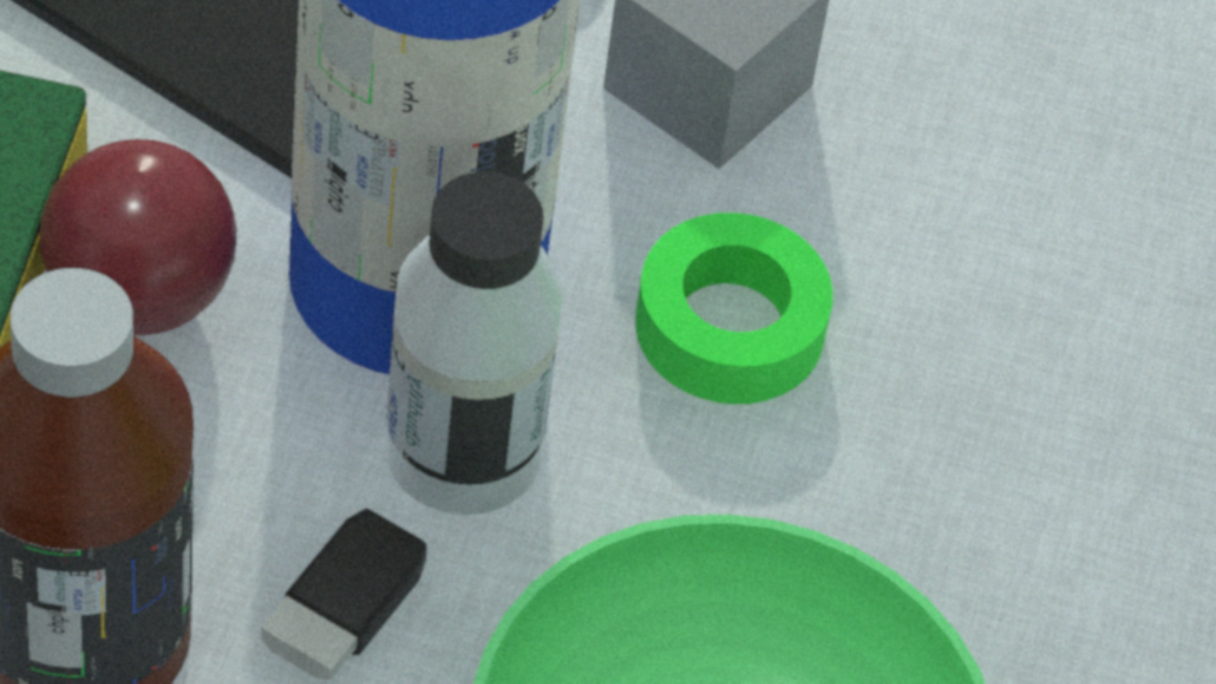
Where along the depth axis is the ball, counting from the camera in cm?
111.5
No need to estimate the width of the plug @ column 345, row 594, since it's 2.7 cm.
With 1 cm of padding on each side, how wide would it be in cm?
4.7
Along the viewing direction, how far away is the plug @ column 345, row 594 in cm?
111.3
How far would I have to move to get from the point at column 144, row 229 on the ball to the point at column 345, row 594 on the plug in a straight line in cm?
12.1
